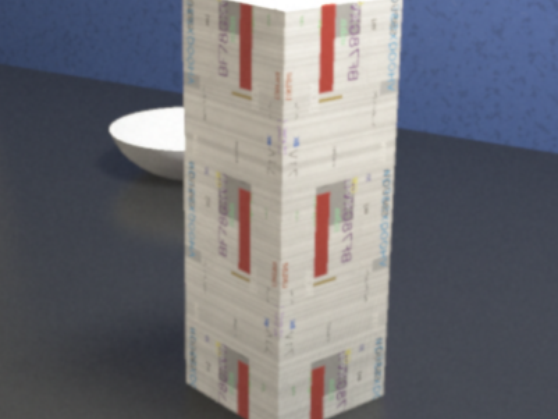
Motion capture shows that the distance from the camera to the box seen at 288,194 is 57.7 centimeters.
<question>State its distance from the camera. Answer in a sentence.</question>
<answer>The depth is 57.7 centimeters.</answer>
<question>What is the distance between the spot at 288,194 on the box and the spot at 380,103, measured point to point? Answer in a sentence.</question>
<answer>I get 6.9 centimeters.</answer>
